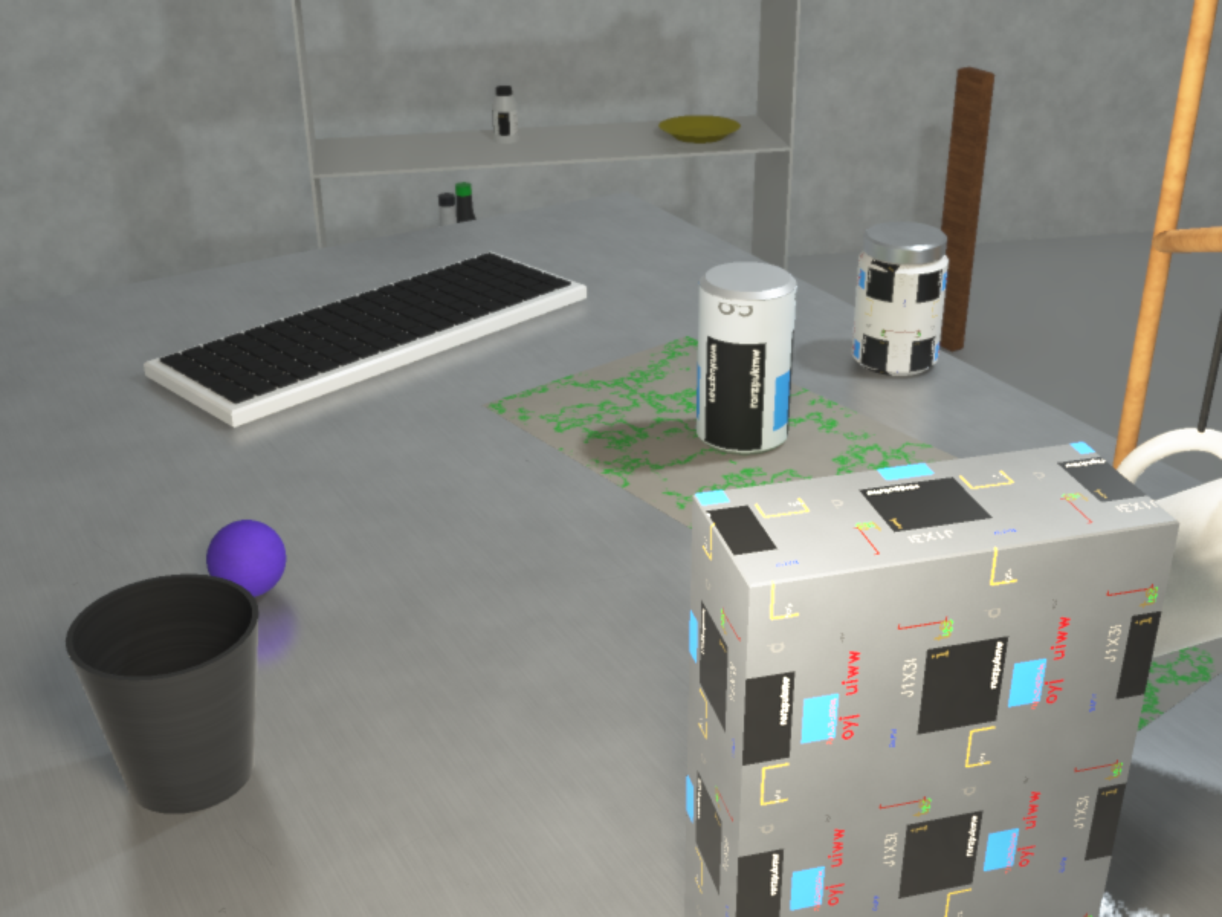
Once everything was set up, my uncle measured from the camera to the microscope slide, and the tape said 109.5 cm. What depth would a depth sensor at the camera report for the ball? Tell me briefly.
The distance between the lens and the ball is 81.8 cm.
